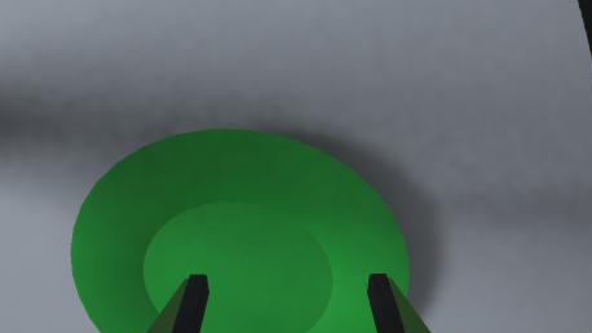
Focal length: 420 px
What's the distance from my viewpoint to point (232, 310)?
0.233 metres.
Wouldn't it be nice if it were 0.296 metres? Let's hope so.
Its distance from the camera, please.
0.233 metres.
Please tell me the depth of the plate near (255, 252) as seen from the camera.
0.218 metres.
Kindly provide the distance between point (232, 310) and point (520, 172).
0.184 metres.
